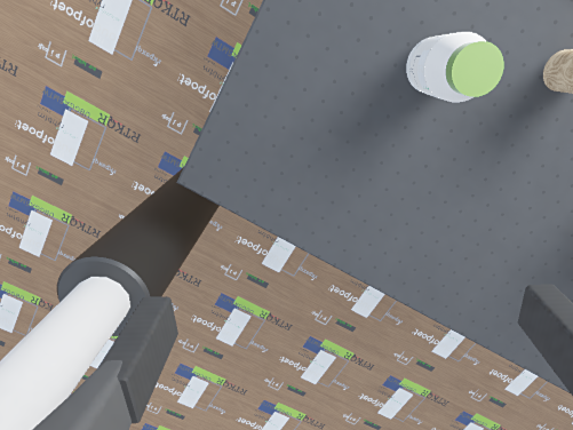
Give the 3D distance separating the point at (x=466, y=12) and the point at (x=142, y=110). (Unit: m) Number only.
0.979
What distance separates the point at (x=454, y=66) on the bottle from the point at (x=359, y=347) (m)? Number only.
1.257
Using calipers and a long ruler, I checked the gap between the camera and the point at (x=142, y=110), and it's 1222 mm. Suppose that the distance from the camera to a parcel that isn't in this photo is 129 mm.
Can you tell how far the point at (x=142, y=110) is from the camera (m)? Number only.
1.222
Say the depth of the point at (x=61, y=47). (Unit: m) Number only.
1.181
